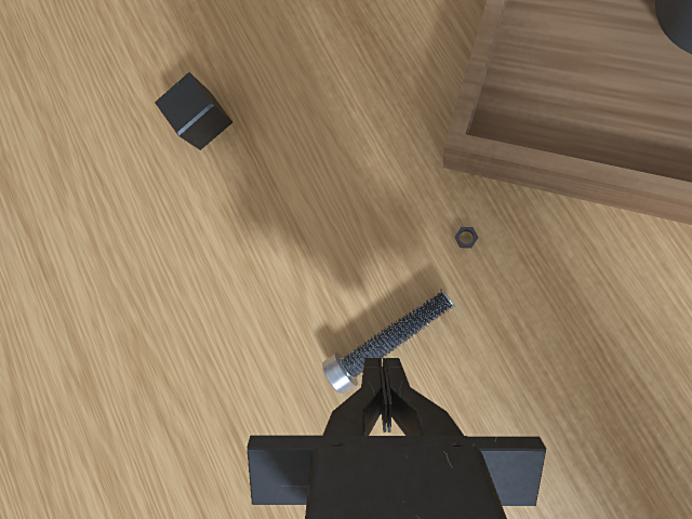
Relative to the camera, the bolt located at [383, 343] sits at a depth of 21.3 centimetres.
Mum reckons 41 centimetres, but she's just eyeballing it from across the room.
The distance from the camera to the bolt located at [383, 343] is 21.3 centimetres.
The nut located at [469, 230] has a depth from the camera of 21.9 centimetres.
